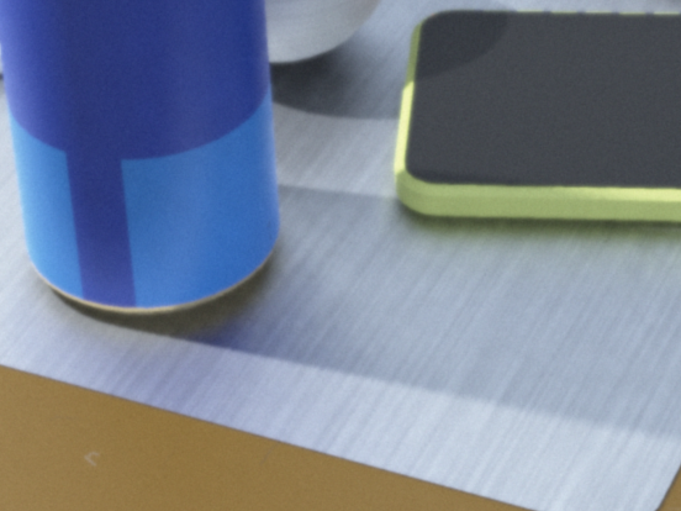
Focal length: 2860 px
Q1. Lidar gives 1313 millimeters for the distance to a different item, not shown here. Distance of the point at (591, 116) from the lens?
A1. Approximately 622 millimeters

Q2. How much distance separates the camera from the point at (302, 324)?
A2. Approximately 583 millimeters

